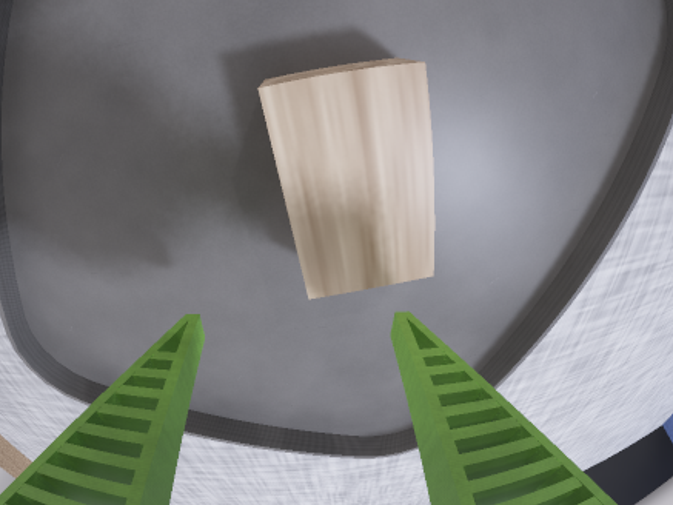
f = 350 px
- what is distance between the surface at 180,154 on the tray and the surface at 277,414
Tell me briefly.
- About 140 millimeters.
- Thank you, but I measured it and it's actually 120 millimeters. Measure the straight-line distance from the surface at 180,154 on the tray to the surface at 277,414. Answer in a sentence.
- I get 120 millimeters.
